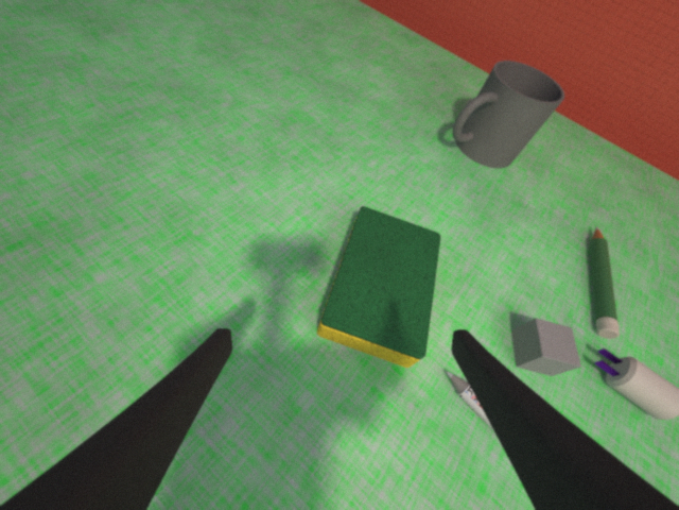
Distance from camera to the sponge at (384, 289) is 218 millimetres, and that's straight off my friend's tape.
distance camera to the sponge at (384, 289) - 218 millimetres
